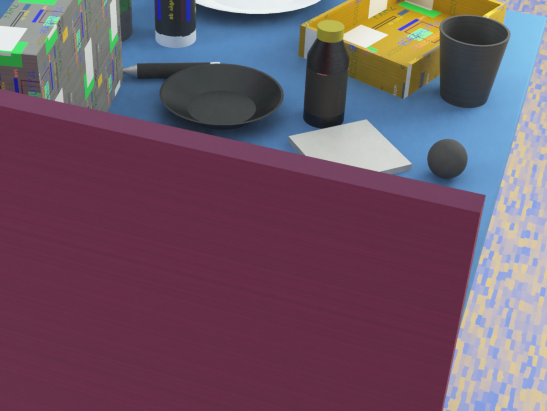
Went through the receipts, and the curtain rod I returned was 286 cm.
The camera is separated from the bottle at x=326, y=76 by 114 cm.
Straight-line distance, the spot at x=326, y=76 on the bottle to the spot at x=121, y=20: 32 cm.
